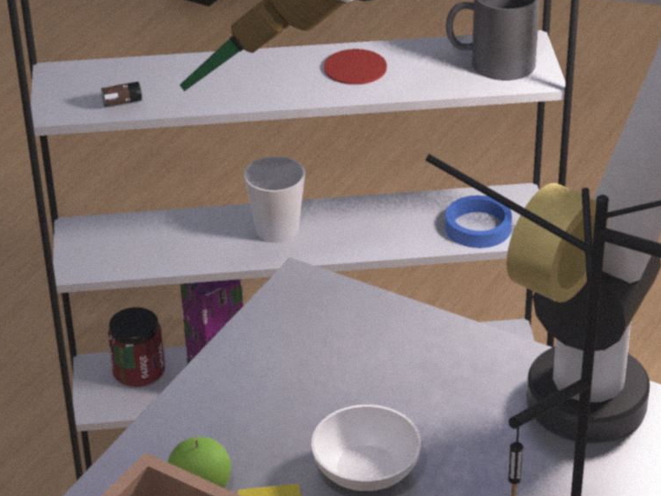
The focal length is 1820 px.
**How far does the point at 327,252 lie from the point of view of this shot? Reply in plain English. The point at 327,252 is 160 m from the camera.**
It looks closer to 2.59 m, so I'd double-check that 160 m.

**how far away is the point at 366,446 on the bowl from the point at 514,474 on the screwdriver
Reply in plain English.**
I'd say 0.35 m.

